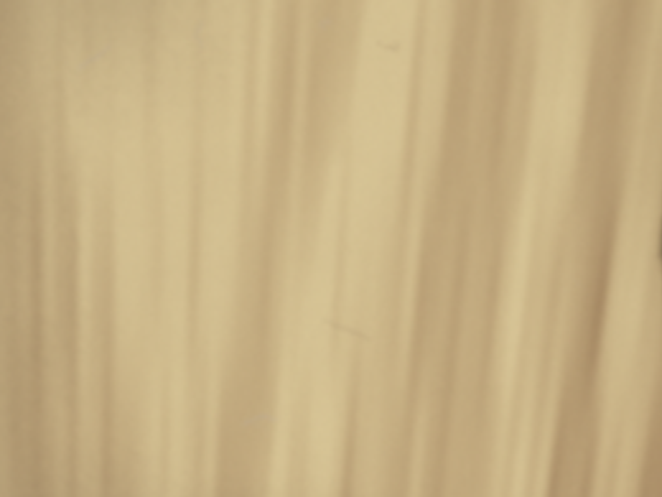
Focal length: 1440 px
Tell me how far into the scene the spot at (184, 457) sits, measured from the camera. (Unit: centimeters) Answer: 20 centimetres
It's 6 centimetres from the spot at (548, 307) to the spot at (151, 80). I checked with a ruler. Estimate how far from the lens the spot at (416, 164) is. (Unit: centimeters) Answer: 19 centimetres
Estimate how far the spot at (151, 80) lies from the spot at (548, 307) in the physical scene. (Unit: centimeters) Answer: 6 centimetres
